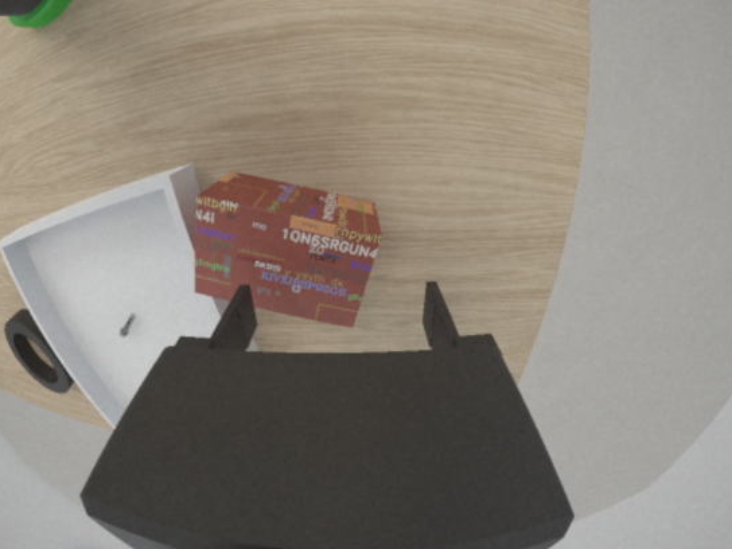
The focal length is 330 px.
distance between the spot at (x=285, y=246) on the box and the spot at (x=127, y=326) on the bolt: 18.9 centimetres.
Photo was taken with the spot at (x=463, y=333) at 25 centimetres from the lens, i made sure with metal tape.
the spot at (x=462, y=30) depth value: 14.5 centimetres.
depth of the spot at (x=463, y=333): 25 centimetres.
